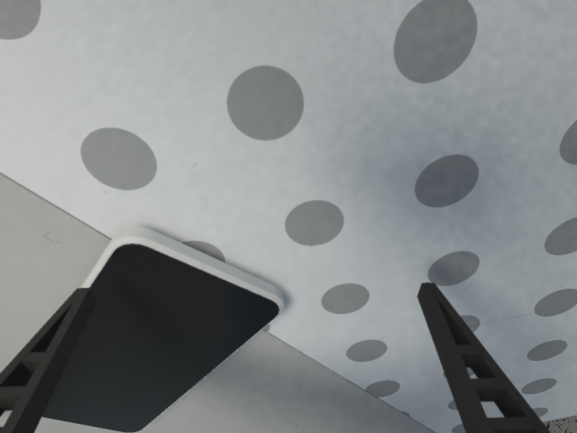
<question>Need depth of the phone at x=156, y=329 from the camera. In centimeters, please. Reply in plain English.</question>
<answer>15.4 cm or so.</answer>
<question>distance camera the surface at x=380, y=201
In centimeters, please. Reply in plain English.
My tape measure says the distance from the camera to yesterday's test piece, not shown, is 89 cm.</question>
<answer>That's 13 cm.</answer>
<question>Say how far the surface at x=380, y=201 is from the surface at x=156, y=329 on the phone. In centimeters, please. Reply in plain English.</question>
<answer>10.8 cm</answer>
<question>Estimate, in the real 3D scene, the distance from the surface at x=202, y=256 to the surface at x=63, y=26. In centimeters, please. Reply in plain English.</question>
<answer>Looks like 8.1 cm.</answer>
